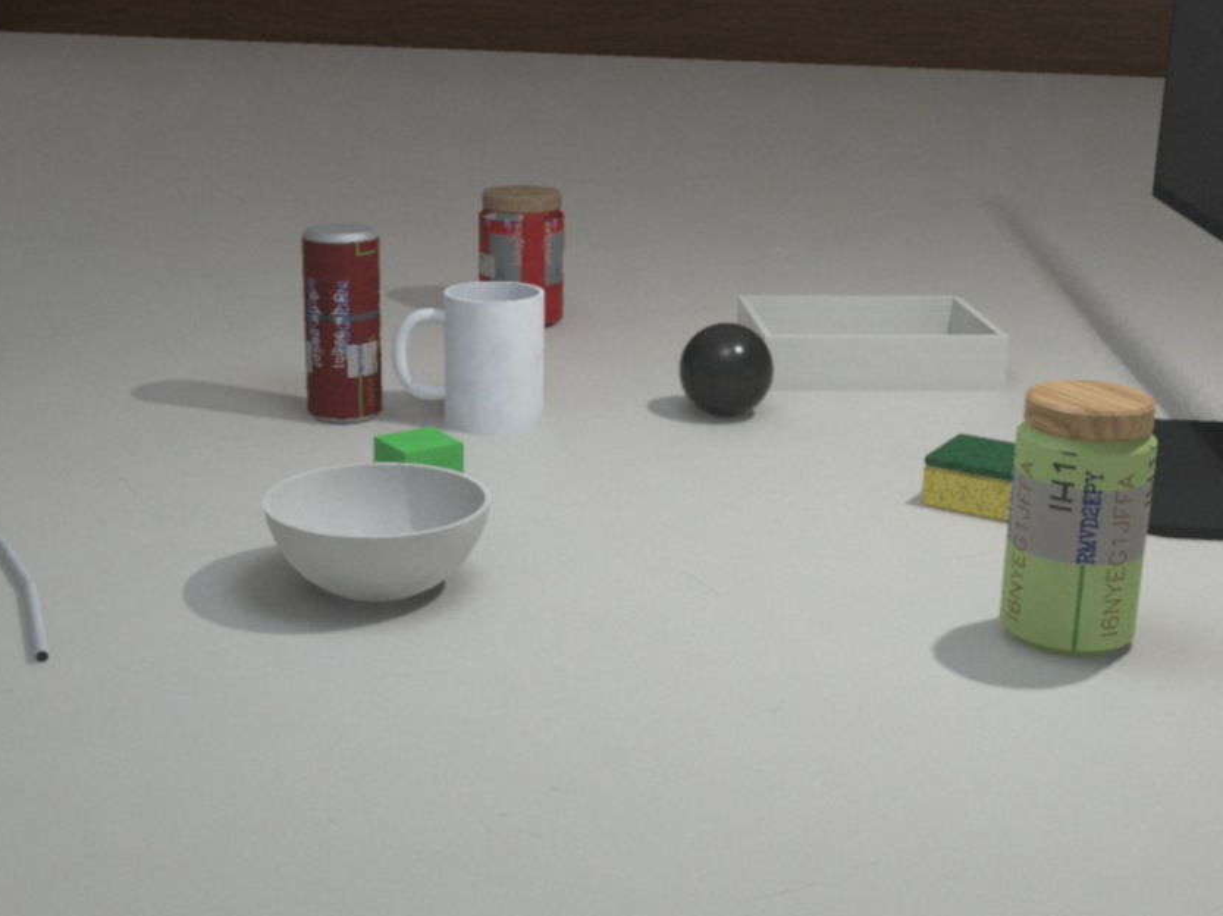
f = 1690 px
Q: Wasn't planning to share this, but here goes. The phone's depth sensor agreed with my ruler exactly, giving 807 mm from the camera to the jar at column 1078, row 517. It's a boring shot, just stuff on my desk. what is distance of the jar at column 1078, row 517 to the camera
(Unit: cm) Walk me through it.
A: Depth ≈ 80.7 cm (as stated)
No estimate is needed, so the answer is 80.7 cm.
